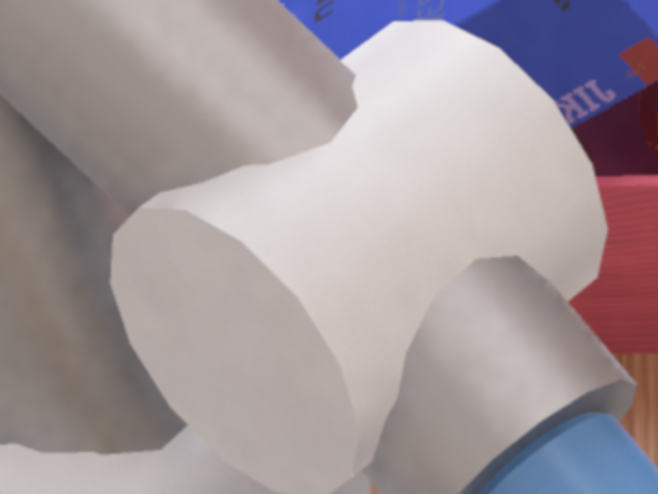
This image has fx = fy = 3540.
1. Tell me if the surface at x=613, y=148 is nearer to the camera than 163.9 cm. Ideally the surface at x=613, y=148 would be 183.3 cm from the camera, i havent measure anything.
Yes.
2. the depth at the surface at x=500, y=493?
84 cm.
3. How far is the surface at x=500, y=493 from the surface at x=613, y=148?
45.3 cm.
